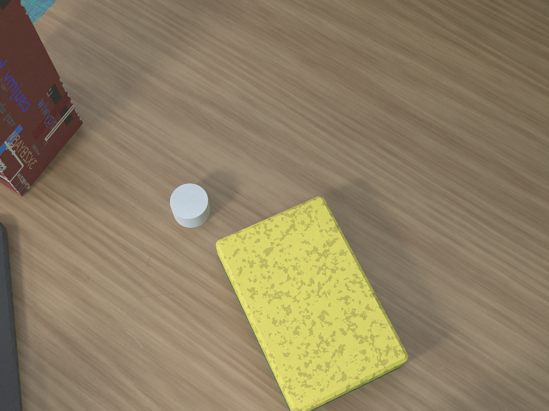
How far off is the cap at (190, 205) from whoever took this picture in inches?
approx. 18.8 inches
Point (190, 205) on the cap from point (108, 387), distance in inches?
approx. 4.8 inches
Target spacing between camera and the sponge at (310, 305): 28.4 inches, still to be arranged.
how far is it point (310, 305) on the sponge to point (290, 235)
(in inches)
approx. 1.8 inches
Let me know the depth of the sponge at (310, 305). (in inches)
approx. 17.5 inches
